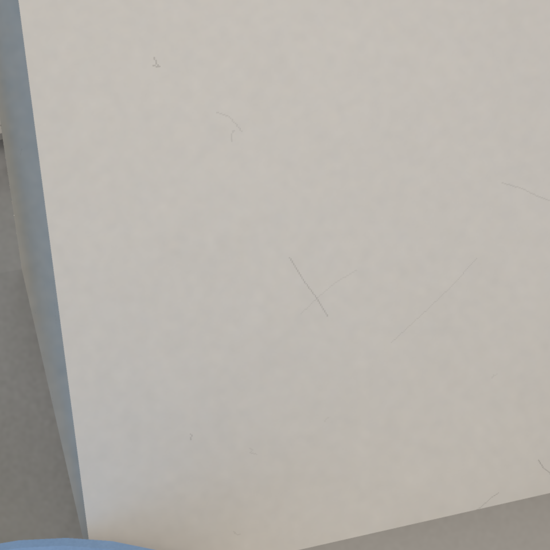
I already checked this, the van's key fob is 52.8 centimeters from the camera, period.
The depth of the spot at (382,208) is 28.8 centimeters.
